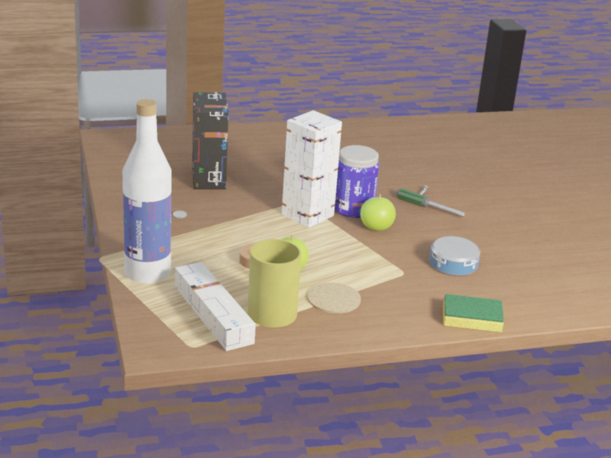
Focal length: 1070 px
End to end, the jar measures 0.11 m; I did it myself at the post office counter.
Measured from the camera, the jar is 1.59 m away.
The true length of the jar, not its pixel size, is 0.11 m.
